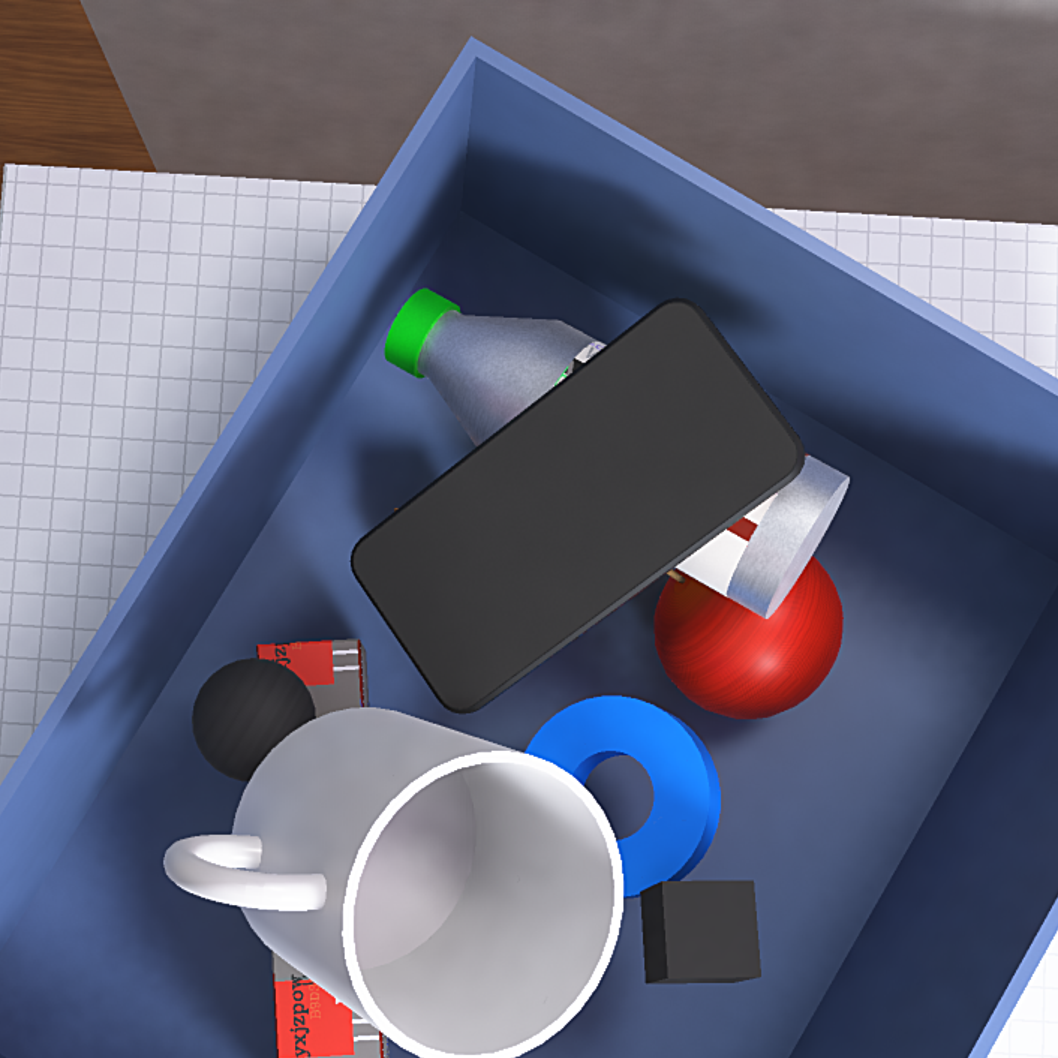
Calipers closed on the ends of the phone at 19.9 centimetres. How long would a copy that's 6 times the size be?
119.4 centimetres
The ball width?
5.3 centimetres
